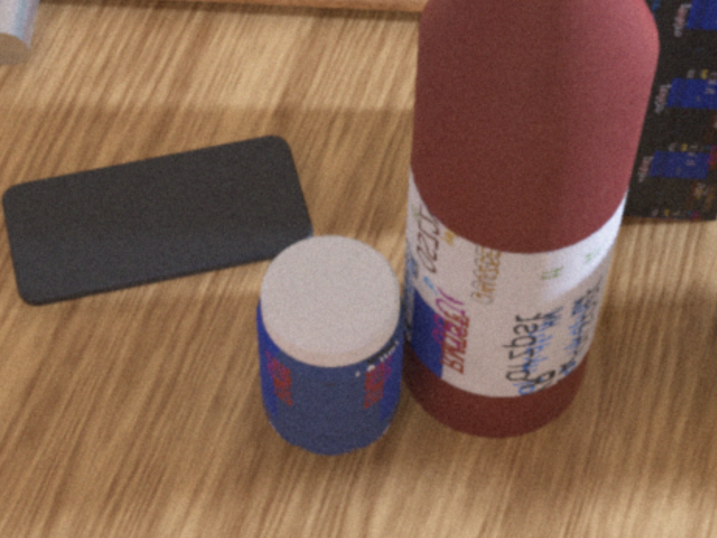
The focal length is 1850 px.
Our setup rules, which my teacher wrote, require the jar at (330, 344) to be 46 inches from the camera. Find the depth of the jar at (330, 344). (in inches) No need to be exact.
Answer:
About 30 inches
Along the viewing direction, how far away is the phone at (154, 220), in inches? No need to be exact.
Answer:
About 36 inches
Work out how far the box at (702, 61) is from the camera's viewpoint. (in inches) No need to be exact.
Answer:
About 32 inches
